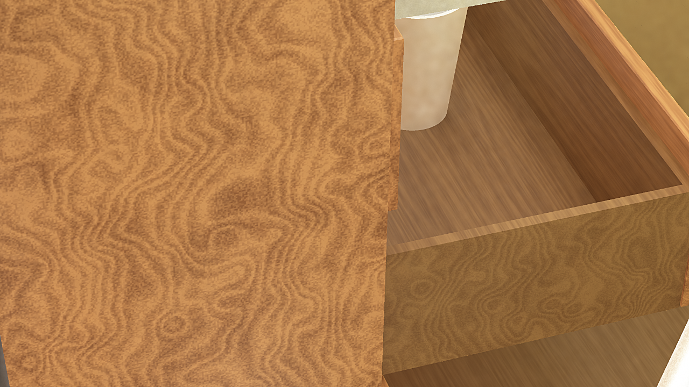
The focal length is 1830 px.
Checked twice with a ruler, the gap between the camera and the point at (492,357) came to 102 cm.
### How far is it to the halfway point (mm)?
It works out to 510 mm.

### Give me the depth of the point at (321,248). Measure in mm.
That's 778 mm.

